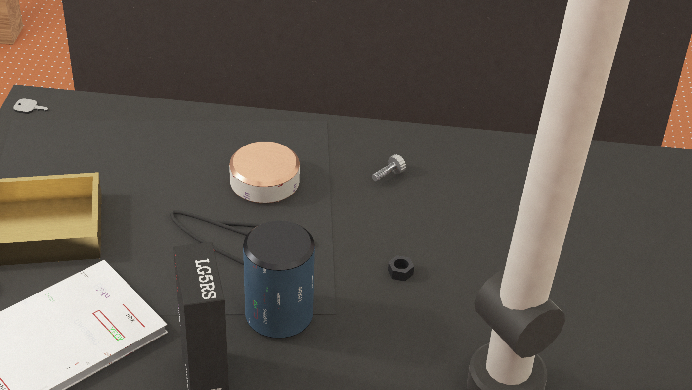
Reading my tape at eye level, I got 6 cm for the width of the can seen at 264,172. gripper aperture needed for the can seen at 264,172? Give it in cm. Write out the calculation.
True size = 6.0 cm, as given
Answer: 6.0 cm
